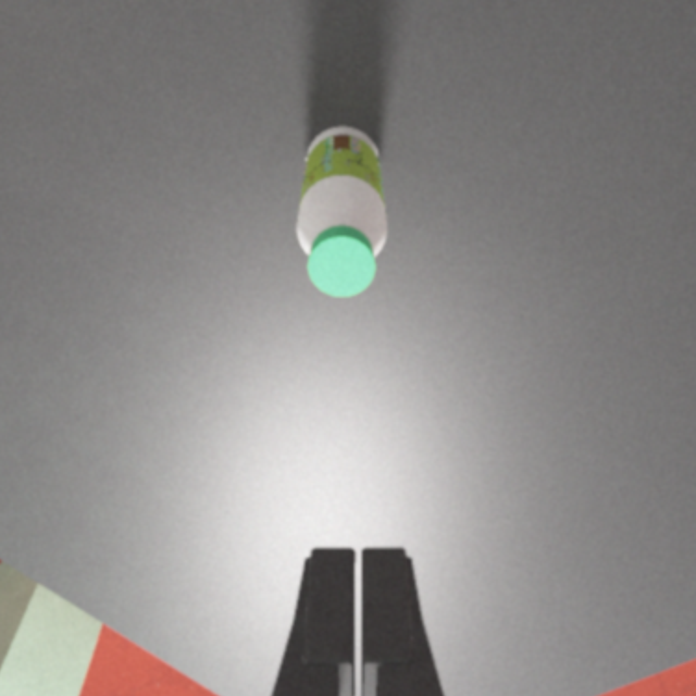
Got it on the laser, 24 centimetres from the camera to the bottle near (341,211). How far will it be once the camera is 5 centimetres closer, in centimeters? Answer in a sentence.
Going by the figure you gave, it's 19 centimetres.

